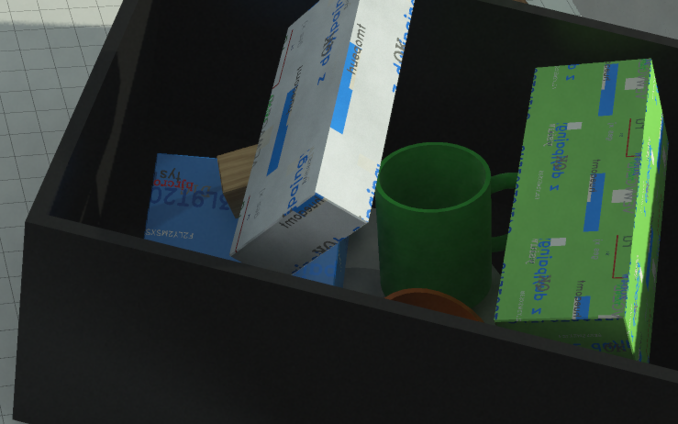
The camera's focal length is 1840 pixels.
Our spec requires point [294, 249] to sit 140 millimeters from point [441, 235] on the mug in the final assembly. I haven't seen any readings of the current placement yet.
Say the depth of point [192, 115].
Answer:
1305 millimeters
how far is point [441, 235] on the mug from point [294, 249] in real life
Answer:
133 millimeters
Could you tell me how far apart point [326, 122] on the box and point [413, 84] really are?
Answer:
244 millimeters
